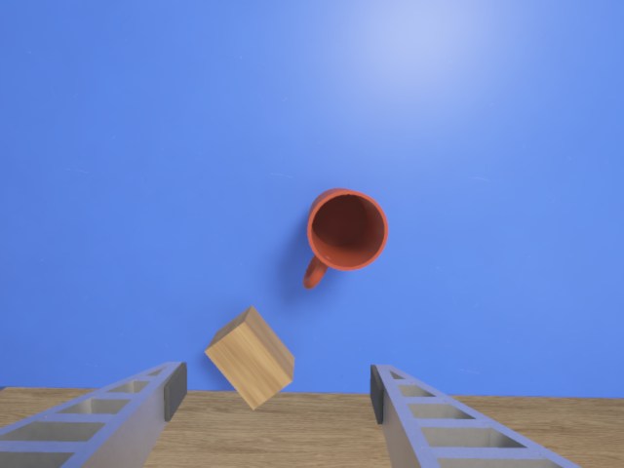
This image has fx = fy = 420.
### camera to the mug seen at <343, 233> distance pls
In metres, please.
Estimated at 0.456m.

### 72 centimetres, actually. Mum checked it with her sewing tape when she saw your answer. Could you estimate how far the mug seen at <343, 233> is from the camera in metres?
0.72m from the camera.

